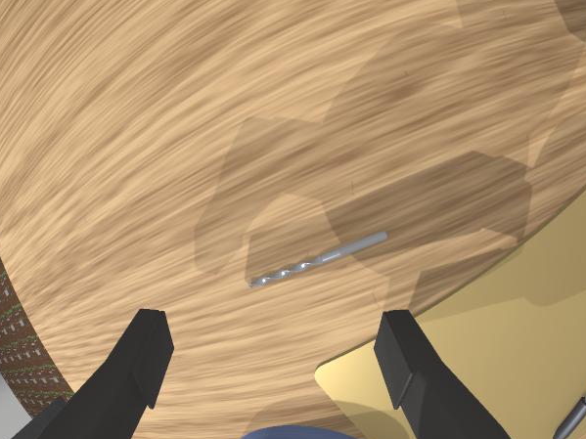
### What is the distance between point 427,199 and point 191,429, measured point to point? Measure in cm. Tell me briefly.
Approximately 19.4 centimeters.

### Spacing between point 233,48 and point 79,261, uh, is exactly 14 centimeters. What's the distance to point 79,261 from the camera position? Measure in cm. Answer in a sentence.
That's 14.2 centimeters.

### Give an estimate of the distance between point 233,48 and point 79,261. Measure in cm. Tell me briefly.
14 centimeters

